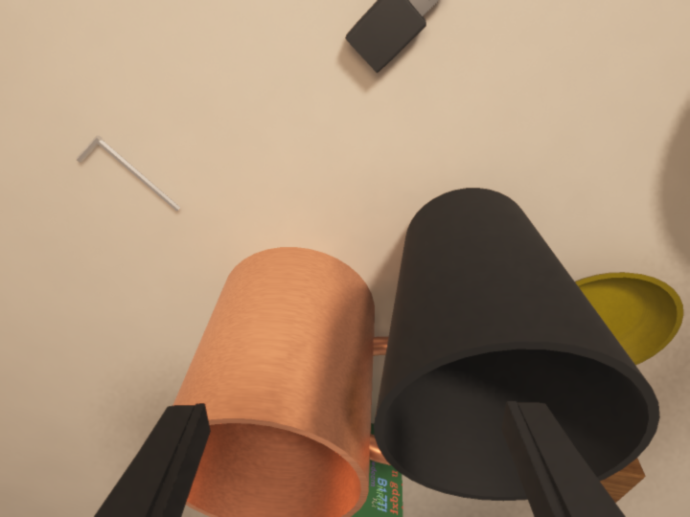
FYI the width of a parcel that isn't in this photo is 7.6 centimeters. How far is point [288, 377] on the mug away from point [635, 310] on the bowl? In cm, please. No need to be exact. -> About 19 centimeters, straight-line.
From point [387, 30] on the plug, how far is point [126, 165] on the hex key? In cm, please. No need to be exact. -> Roughly 14 centimeters in a straight line.
